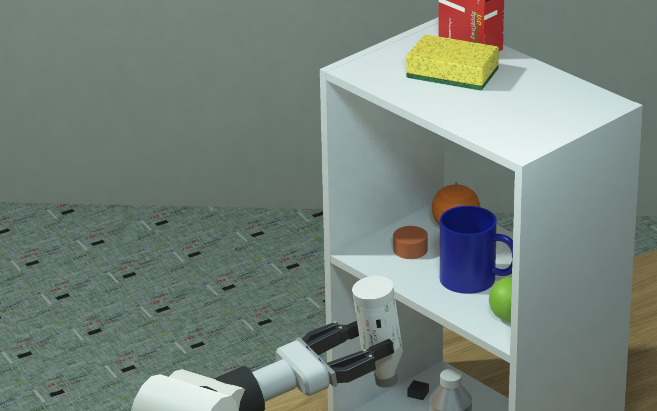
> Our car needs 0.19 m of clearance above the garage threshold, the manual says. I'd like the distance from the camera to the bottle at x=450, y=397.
3.11 m.
